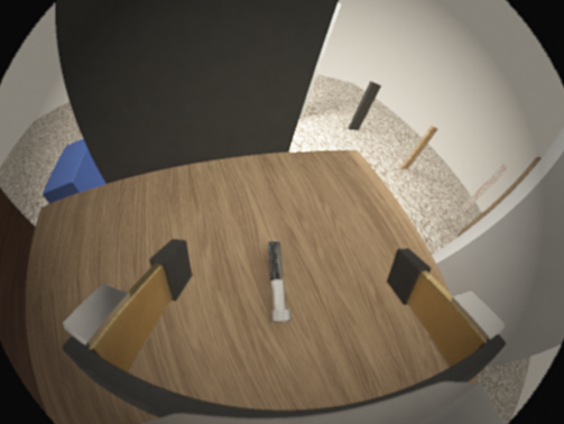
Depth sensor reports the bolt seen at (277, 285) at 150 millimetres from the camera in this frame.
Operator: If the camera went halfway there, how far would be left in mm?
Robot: 75 millimetres
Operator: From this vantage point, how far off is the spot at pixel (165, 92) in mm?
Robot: 298 millimetres
